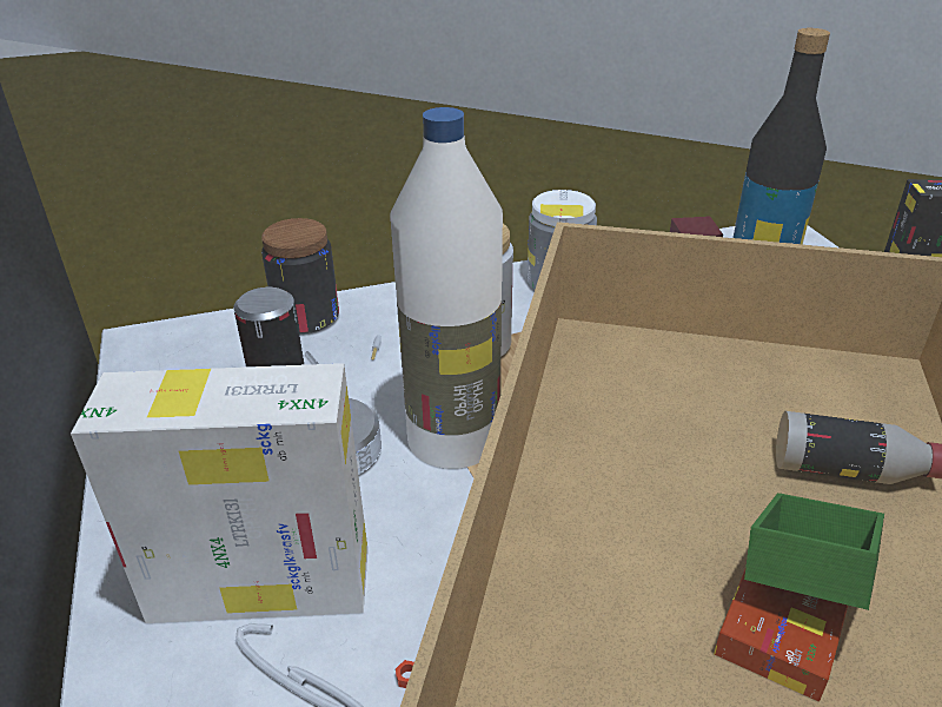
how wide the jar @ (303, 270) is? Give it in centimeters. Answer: Around 7.2 cm across.
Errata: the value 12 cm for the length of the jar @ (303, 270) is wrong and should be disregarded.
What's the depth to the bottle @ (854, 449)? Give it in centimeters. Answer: Roughly 68.9 cm.
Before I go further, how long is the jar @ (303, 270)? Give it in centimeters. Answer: Around 12.5 cm, longest side.
